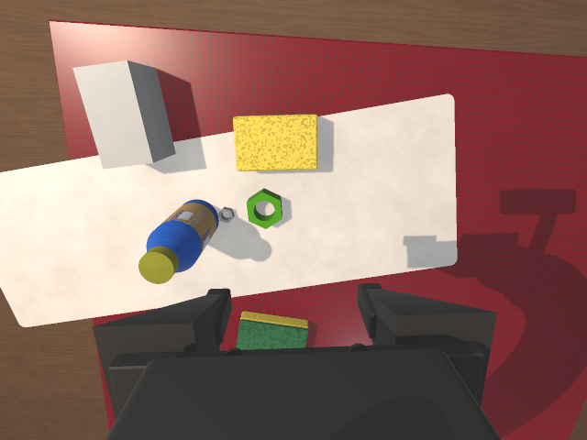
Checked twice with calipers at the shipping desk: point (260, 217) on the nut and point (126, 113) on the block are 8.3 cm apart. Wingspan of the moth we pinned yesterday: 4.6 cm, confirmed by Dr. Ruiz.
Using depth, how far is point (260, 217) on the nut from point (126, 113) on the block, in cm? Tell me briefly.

Straight line: 8.3 cm.

